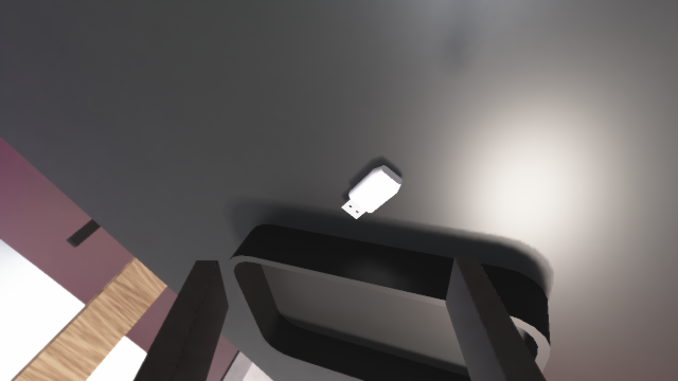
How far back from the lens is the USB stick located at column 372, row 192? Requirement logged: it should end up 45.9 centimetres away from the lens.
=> About 20.7 centimetres
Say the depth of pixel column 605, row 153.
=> About 15.7 centimetres
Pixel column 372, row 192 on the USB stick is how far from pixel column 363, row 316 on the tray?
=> About 13.8 centimetres
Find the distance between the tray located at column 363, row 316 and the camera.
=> About 30 centimetres
